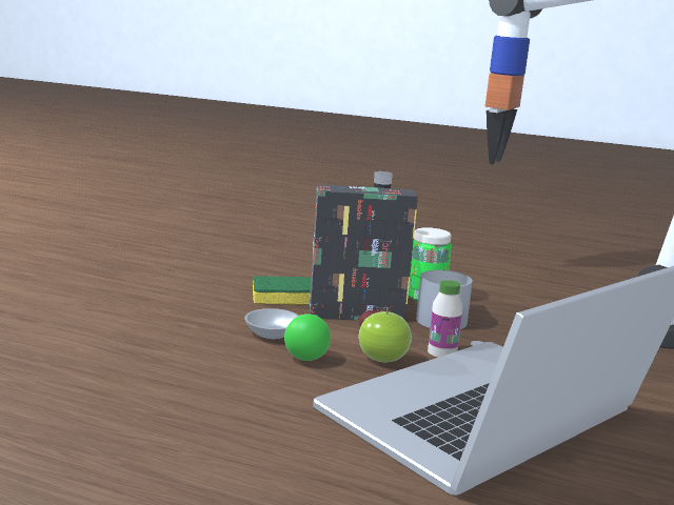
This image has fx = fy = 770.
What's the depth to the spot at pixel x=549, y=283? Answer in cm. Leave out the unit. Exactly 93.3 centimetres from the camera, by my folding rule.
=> 93.3
